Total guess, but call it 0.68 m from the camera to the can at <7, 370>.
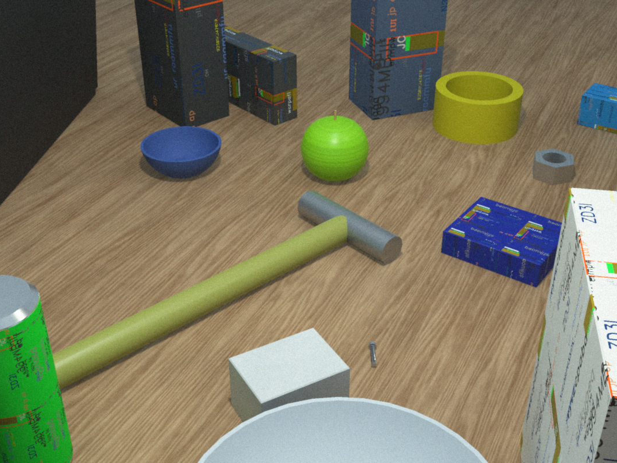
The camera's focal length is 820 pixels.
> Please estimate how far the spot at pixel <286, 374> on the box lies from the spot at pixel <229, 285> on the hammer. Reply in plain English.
The spot at pixel <286, 374> on the box and the spot at pixel <229, 285> on the hammer are 0.142 m apart.
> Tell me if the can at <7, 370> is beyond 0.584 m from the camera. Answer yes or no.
No
